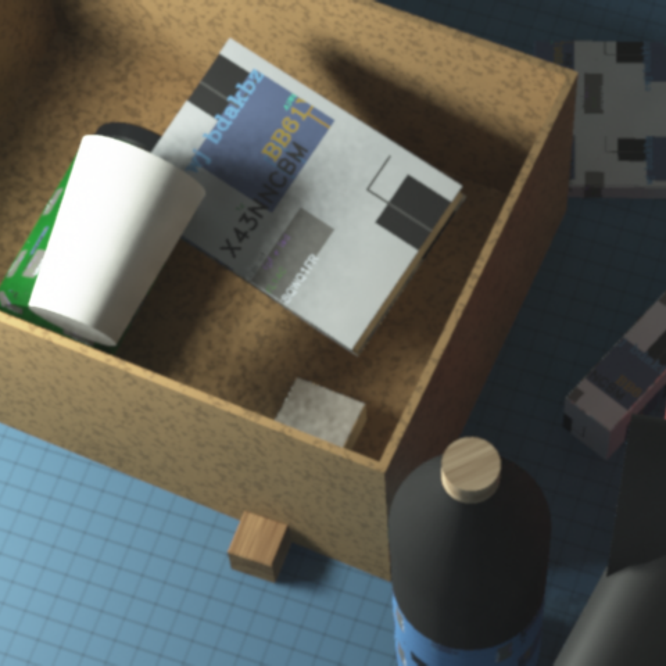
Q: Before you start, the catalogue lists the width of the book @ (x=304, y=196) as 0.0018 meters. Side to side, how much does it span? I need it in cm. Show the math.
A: 0.0018 meters can't be right, so I'll go by the picture.
Depth ≈ 150.8 cm
Edges: (240, 277), (349, 114)
Apparent size = sqrt((349 - 240)^2 + (277 - 114)^2) = 196 px
Focal length ≈ 2370 px
True size = depth * apparent size / focal length = 150.8 * 196 / 2370 = 12.5 cm
